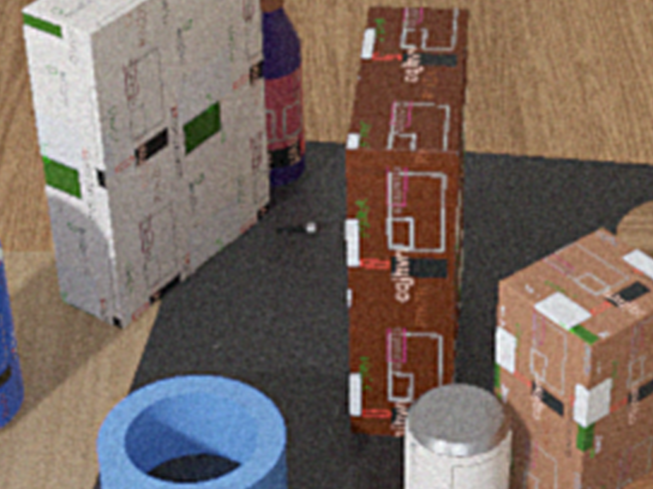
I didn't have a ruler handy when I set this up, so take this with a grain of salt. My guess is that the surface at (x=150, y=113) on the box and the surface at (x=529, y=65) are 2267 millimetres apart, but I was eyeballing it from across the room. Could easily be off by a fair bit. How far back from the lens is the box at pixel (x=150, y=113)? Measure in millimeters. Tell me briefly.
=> Around 1151 millimetres.
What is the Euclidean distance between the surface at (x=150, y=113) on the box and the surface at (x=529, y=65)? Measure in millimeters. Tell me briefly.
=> Close to 1789 millimetres.
